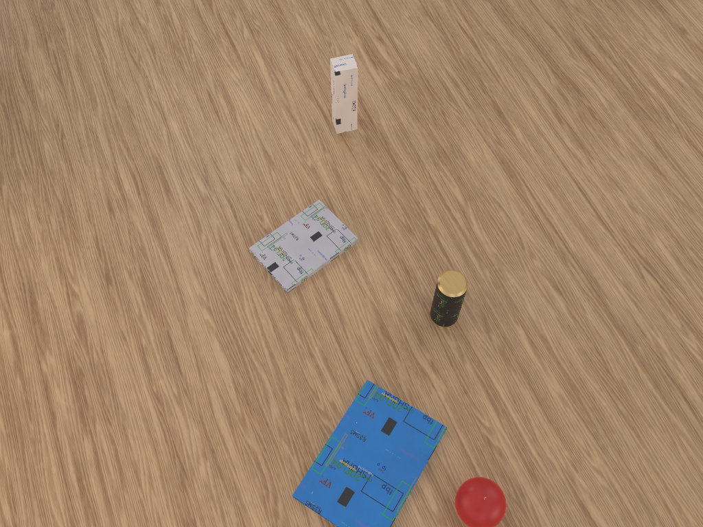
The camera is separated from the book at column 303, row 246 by 140.2 cm.
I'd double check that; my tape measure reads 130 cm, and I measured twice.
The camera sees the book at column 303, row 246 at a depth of 130 cm.
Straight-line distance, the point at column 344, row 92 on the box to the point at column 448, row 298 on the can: 46.3 cm.
